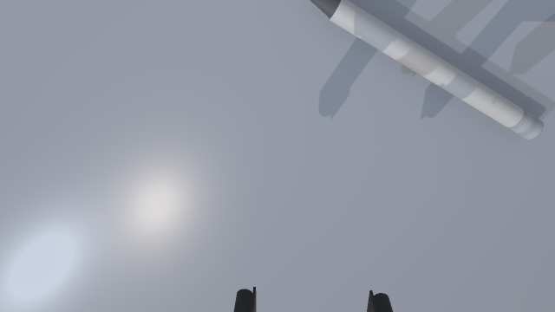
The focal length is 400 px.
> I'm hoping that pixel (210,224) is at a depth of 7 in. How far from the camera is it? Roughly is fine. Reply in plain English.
8 in from the camera.
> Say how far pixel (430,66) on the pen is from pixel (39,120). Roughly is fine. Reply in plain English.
Looks like 7 in.
